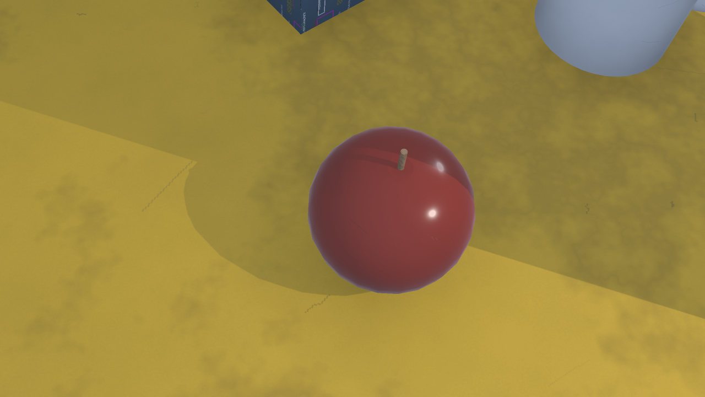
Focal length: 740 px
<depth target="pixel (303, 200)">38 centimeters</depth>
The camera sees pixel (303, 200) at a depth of 38 centimeters.
